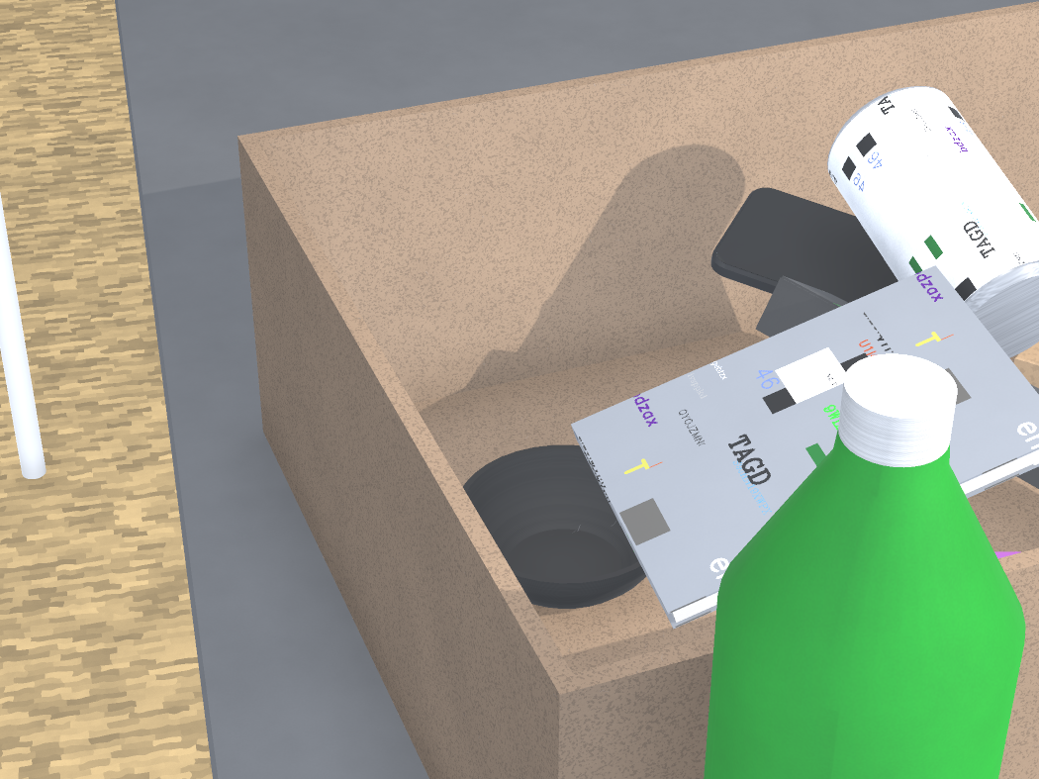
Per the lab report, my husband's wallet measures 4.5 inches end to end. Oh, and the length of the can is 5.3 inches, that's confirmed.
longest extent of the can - 5.3 inches
